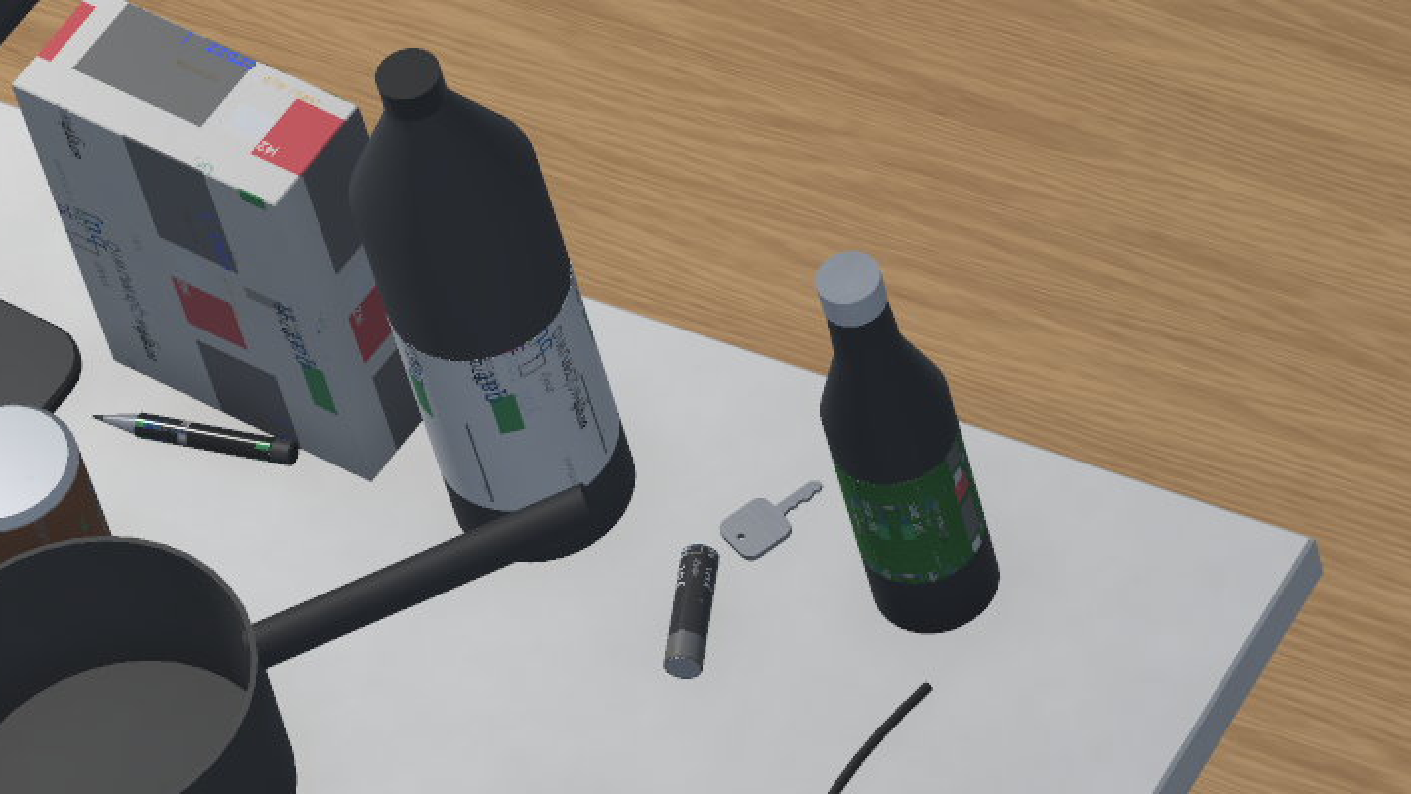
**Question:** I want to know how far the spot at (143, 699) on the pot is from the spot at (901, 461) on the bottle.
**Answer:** The direct distance between the spot at (143, 699) on the pot and the spot at (901, 461) on the bottle works out to 0.4 meters.

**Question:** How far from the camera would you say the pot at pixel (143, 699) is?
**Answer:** In camera coordinates, the pot at pixel (143, 699) has a depth of 5.62 meters.

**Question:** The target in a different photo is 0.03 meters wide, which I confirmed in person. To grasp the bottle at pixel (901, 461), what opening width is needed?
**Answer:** For the bottle at pixel (901, 461), the width is 0.06 meters.

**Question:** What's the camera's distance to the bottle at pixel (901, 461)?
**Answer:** The camera is separated from the bottle at pixel (901, 461) by 5.45 meters.

